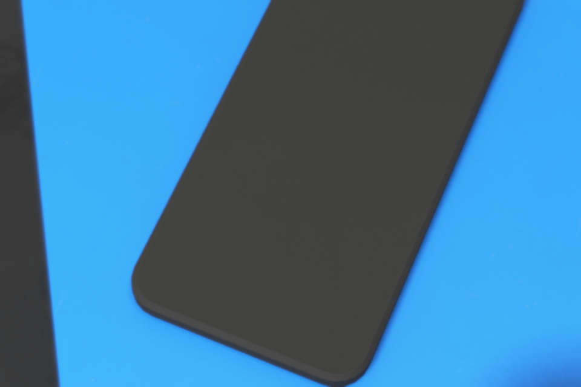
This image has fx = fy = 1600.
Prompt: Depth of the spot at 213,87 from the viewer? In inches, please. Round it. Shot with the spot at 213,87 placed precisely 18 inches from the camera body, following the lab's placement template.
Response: 18 inches

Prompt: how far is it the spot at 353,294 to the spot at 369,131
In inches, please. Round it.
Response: ~2 inches

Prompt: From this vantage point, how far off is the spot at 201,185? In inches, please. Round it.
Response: ~17 inches

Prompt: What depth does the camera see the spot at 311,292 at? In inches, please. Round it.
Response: ~17 inches

